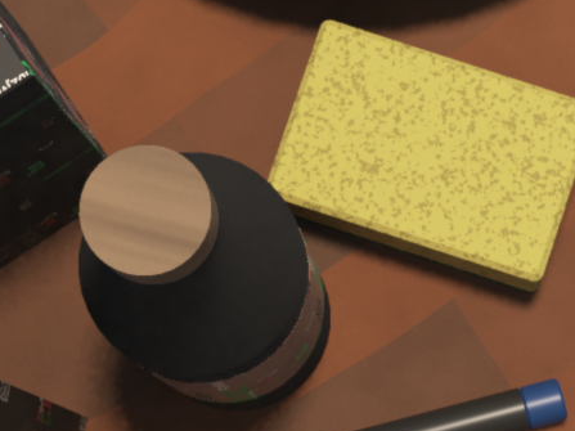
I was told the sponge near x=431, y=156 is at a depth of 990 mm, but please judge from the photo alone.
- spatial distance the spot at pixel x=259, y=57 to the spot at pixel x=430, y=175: 81 mm
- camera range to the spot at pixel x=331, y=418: 764 mm
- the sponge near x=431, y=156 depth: 737 mm
